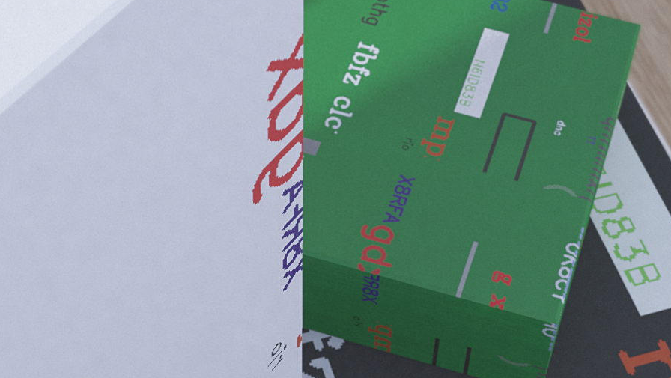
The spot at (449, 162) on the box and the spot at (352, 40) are 4 cm apart.
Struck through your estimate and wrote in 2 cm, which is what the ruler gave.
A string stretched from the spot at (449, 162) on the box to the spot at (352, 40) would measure 2 cm.
